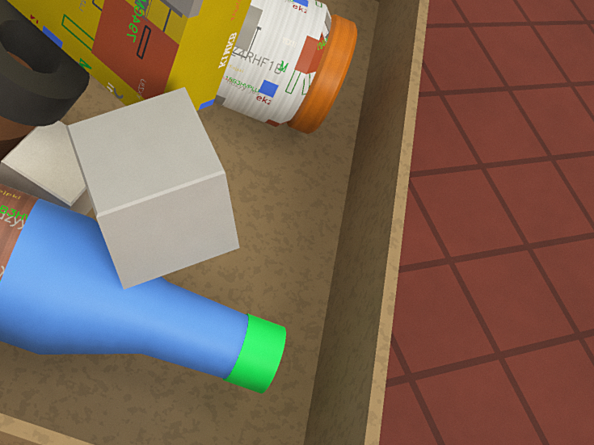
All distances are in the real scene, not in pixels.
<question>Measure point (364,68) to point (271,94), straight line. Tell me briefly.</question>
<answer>That's roughly 12.2 cm.</answer>
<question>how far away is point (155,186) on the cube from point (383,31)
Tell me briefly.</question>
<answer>Around 28.4 cm.</answer>
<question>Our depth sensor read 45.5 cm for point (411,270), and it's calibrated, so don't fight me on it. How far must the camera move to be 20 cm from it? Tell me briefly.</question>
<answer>Going by the figure you gave, it's 25.5 cm.</answer>
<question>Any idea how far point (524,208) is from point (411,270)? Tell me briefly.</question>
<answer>I get 9.5 cm.</answer>
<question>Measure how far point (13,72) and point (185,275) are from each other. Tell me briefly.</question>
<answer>I get 11.3 cm.</answer>
